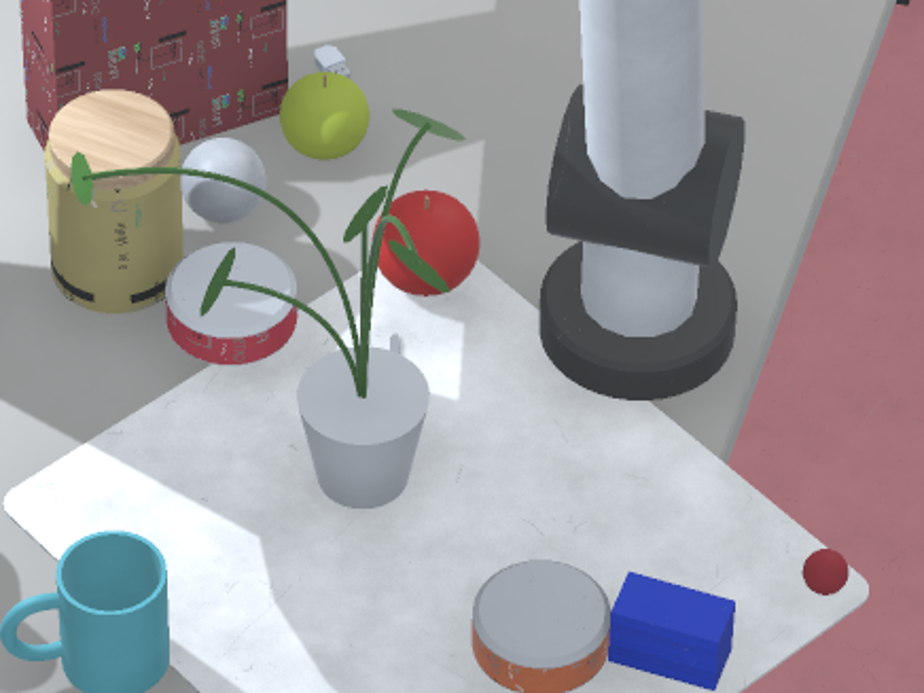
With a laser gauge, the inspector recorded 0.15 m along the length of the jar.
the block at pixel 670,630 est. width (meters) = 0.08
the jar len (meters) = 0.15
